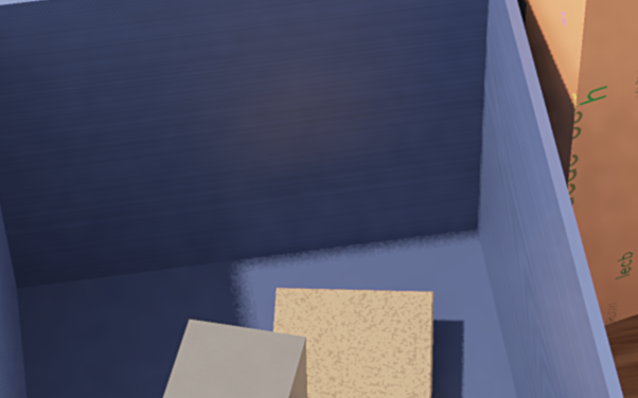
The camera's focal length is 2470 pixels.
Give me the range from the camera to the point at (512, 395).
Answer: Around 97.8 centimetres.
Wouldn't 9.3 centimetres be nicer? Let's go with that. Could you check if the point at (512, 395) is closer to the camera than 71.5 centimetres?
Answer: Nope.
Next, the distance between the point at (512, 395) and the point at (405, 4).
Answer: Roughly 16.8 centimetres in a straight line.
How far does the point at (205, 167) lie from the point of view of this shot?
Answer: Close to 97.4 centimetres.
